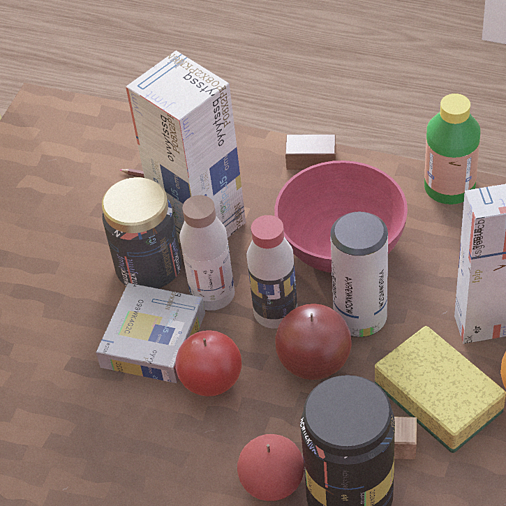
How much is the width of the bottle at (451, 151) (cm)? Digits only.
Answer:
5.5
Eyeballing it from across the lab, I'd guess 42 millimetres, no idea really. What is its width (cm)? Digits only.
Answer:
5.5
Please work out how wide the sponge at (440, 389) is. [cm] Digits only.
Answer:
7.5
